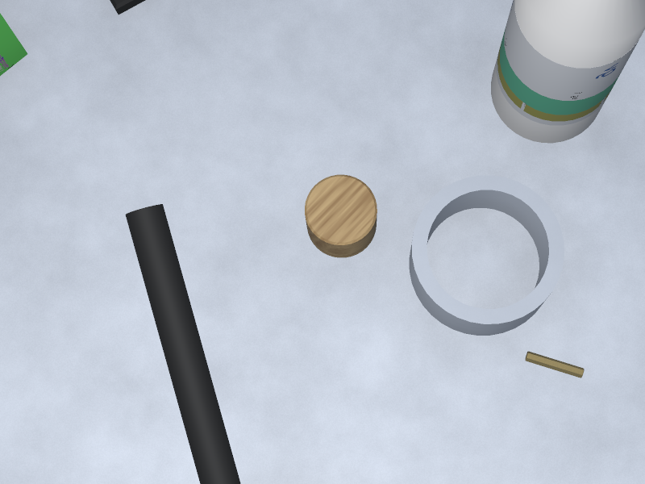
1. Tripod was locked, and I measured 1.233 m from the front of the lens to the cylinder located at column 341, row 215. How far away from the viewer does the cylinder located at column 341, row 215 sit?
1.233 m
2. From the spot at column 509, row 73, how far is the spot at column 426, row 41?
0.148 m
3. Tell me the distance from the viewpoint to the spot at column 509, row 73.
1.201 m
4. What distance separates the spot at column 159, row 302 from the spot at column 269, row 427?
0.218 m
